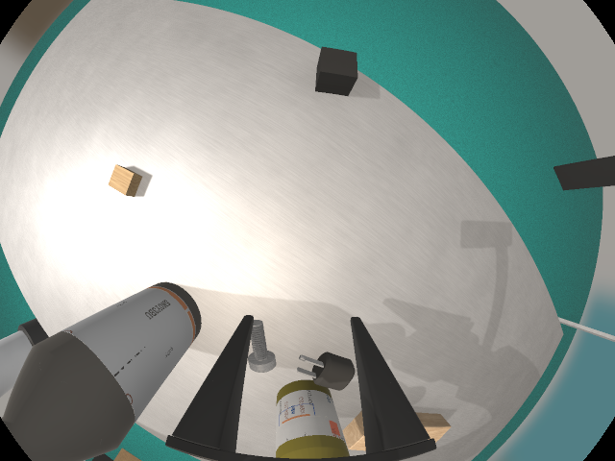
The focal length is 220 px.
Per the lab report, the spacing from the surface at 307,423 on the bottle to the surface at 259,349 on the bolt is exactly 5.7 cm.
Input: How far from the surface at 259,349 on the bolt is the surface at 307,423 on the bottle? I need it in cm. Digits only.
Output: 5.7
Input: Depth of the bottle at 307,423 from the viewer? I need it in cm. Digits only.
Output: 9.8
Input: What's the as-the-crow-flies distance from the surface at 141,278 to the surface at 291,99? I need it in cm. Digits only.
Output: 16.8
